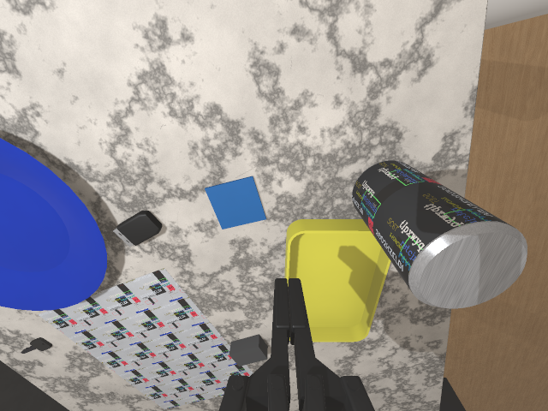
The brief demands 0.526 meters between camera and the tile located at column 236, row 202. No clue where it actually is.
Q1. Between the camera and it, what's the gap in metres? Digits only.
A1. 0.246

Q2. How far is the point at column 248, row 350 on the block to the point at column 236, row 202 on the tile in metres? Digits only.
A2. 0.23

